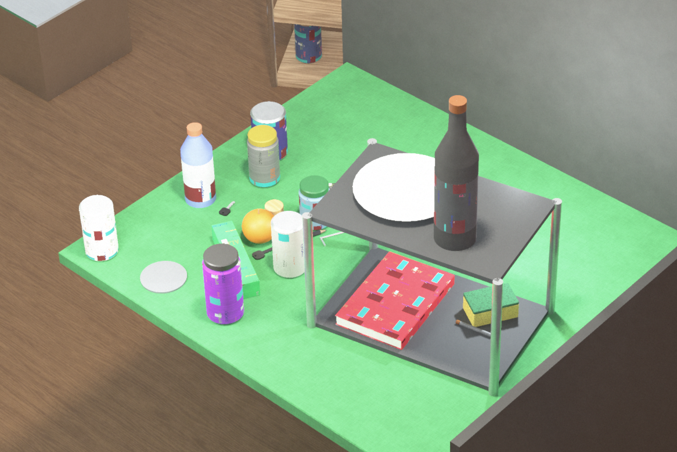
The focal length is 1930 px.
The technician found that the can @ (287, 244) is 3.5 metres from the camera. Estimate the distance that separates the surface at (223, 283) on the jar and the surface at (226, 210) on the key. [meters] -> 0.34 metres
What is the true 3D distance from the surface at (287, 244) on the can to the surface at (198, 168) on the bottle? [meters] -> 0.27 metres
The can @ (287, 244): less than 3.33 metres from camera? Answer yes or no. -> no
